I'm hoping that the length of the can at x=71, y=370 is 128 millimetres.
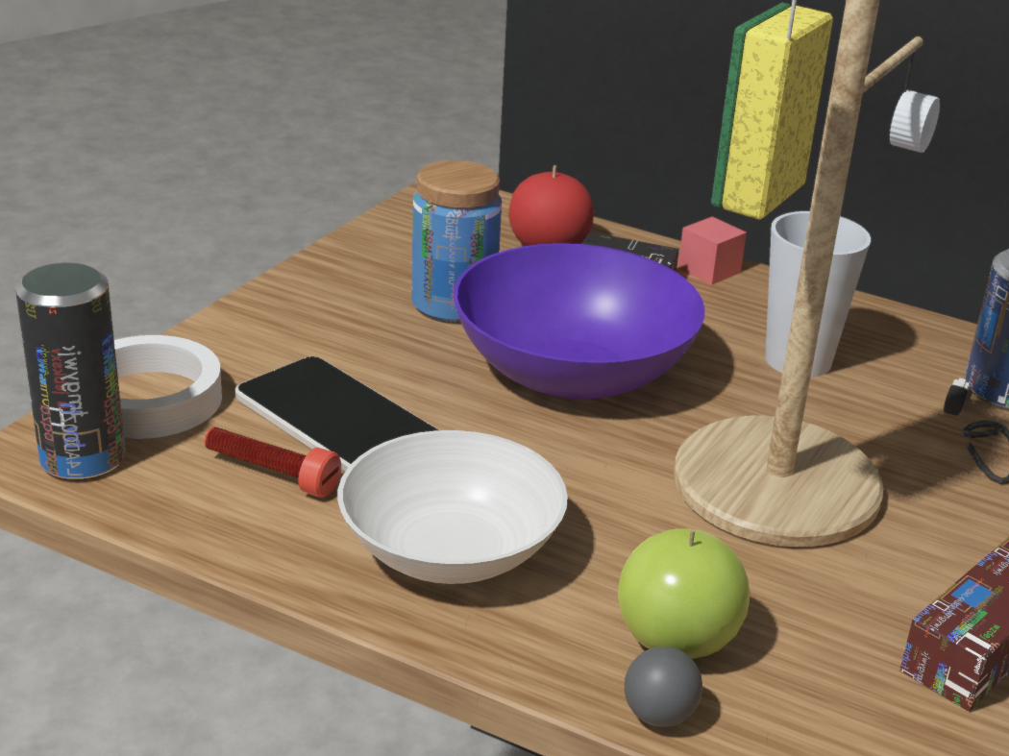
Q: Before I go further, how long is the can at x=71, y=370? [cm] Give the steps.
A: Distance ≈ 90.3 cm
Endpoints: (59, 264), (83, 479)
Apparent span = √((83 - 59)² + (479 - 264)²) = 216 px
Focal length ≈ 1440 px
Actual span = distance · apparent span / focal length = 90.3 · 216 / 1440 = 13.5 cm
